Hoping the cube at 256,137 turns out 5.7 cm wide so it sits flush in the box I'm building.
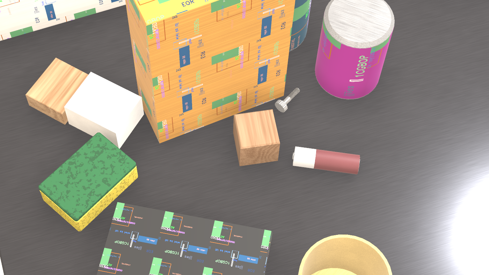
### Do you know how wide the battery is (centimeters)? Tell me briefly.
About 2 cm across.

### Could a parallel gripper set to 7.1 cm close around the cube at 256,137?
Yes

